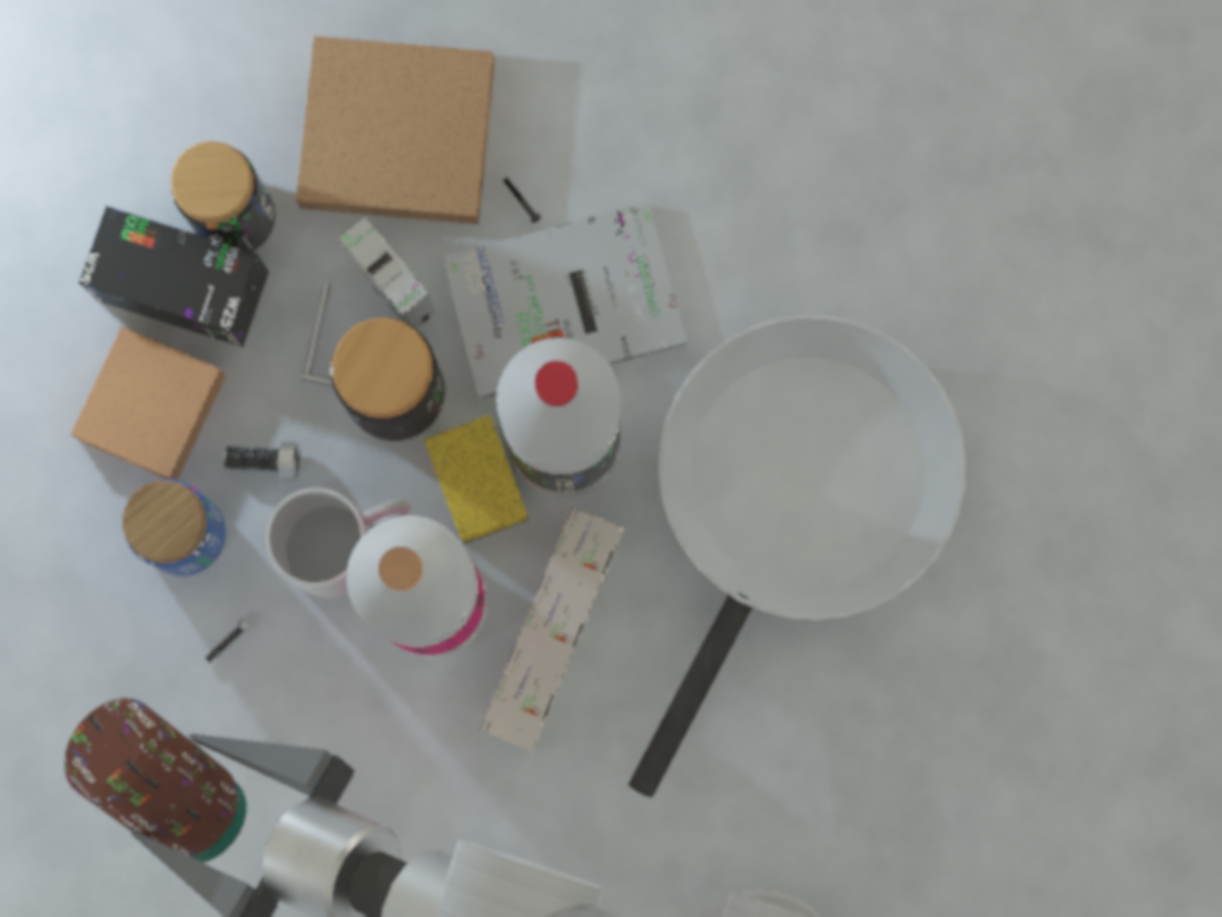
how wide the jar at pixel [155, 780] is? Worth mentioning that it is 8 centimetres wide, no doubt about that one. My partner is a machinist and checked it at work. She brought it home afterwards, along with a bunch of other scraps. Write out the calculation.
Physical size = 8.0 cm (your figure)
Answer: 8.0 cm
